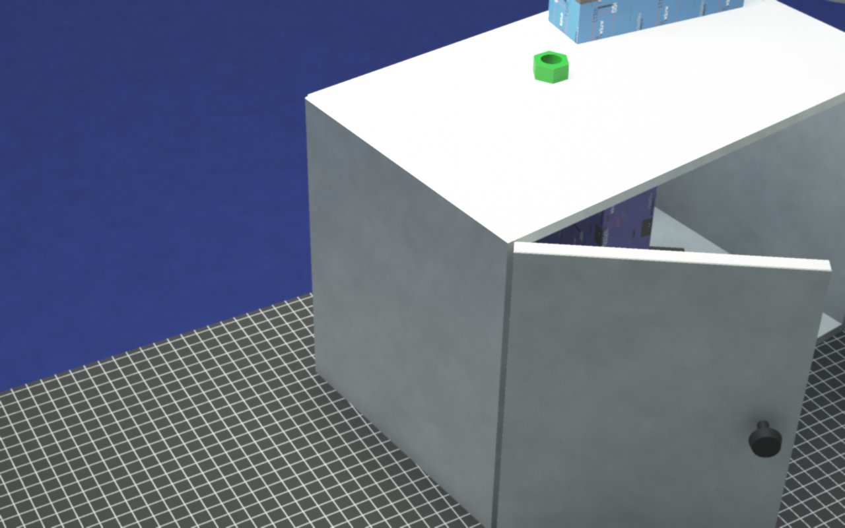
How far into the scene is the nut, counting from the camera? 4.5 feet
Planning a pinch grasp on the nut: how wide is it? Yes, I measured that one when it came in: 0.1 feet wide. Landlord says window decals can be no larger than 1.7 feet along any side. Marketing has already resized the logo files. 0.1 feet
